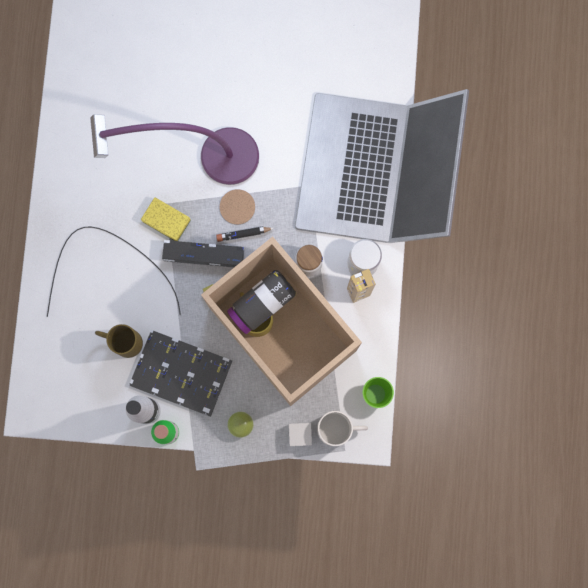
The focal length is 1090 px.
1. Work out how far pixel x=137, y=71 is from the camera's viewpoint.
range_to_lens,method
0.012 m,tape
I think there's been a mix-up: it looks like 2.63 m, not 0.012 m.
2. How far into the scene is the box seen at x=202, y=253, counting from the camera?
2.53 m
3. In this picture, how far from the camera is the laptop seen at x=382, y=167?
2.58 m
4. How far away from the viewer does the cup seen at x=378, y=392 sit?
2.52 m
